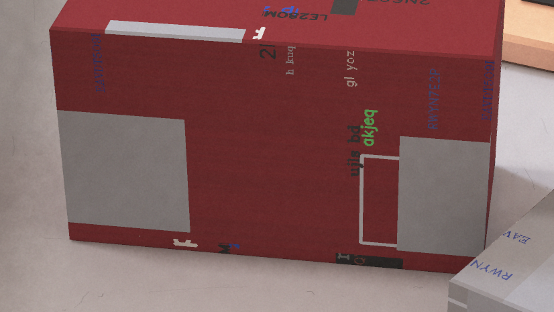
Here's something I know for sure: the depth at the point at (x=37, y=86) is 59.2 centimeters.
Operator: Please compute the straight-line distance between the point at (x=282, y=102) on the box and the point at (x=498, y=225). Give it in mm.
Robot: Around 87 millimeters
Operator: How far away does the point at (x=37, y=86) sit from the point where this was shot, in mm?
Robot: 592 millimeters
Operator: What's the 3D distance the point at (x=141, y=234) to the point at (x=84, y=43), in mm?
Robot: Around 65 millimeters
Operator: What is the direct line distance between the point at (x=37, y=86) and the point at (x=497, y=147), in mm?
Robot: Around 165 millimeters
